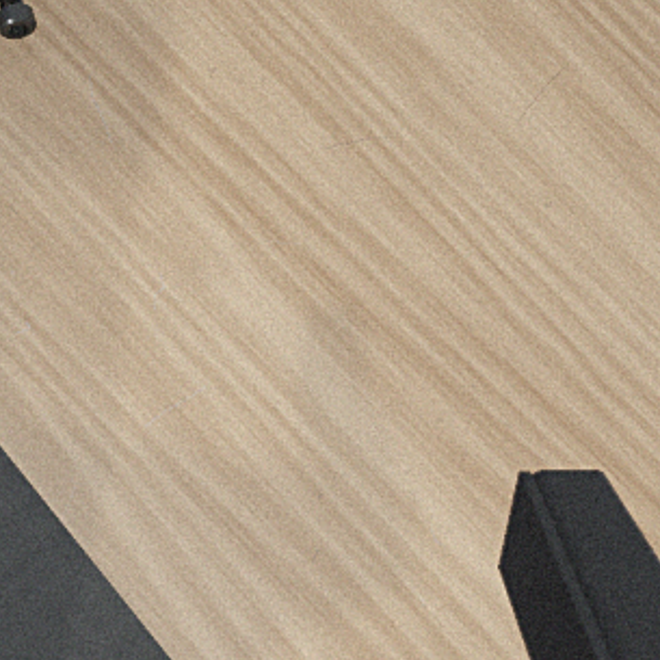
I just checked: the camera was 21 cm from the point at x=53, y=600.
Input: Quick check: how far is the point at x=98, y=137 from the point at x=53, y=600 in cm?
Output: 10.7 cm
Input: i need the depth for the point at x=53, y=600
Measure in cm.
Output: 21 cm
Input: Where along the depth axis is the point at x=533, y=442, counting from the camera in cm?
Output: 24.6 cm
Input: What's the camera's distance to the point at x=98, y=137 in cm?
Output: 23.8 cm
